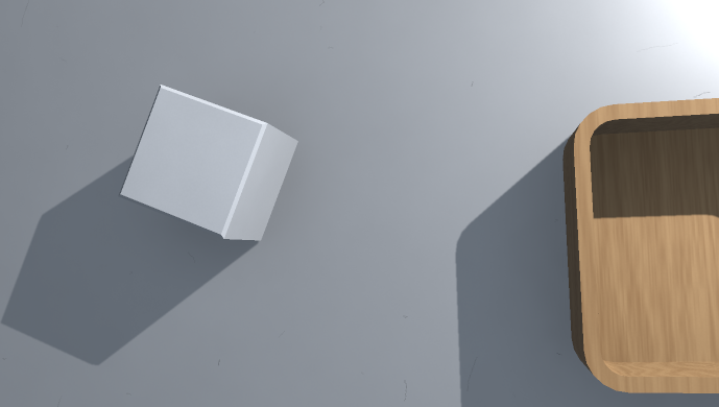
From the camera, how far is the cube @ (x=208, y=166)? Around 29.6 centimeters
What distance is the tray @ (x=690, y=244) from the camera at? Around 30.6 centimeters
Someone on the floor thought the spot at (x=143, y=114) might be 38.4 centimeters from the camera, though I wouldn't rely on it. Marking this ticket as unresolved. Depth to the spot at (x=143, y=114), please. Around 35.9 centimeters
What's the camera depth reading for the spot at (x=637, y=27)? Around 31.9 centimeters
